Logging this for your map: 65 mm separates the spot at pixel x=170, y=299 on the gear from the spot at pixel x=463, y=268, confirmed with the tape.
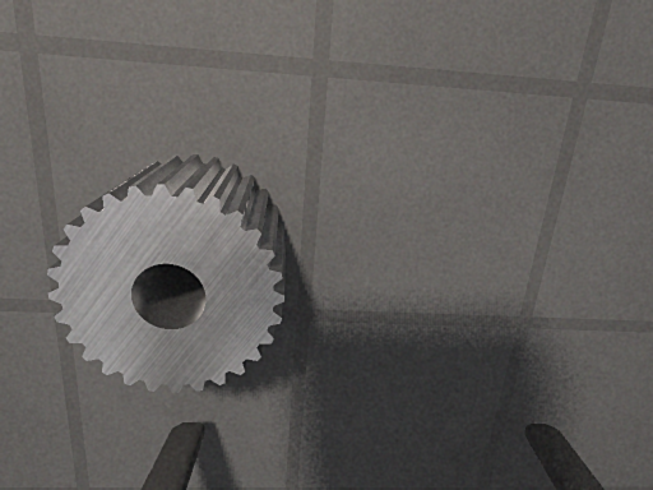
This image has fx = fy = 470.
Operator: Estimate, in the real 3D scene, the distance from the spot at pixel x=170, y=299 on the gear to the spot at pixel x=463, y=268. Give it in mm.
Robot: 65 mm
